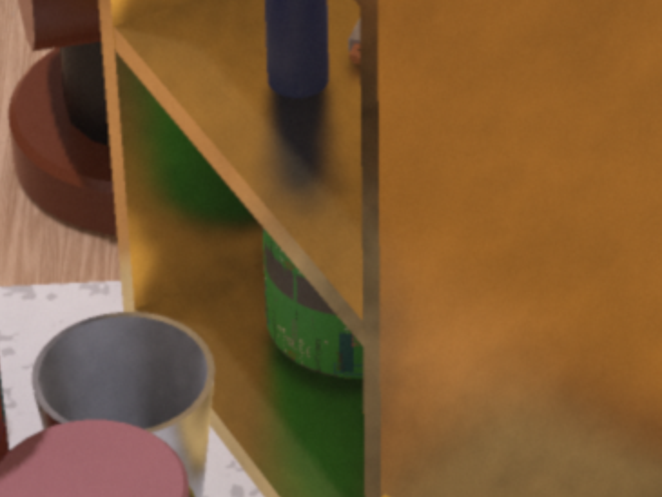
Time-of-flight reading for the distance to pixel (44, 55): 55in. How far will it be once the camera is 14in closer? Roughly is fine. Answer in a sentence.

Going by the figure you gave, it's 41in.

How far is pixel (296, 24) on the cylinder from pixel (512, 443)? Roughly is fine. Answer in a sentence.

Going straight from pixel (296, 24) on the cylinder to pixel (512, 443) covers 7in.

